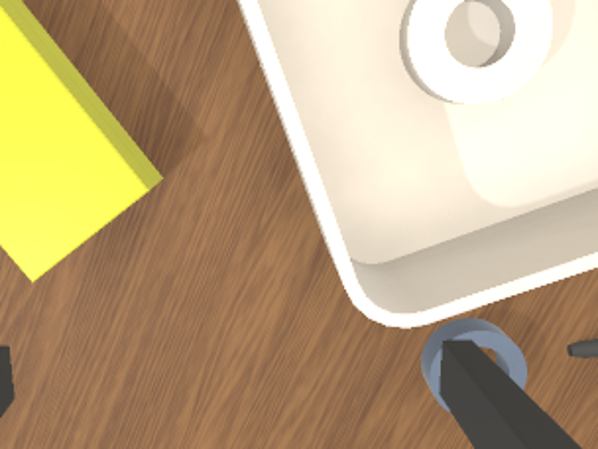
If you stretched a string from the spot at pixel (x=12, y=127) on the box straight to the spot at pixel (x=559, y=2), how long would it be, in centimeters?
26.5cm

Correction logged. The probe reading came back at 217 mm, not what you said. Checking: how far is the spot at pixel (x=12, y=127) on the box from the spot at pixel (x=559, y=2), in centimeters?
21.7cm

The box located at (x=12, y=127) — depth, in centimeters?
22.6cm

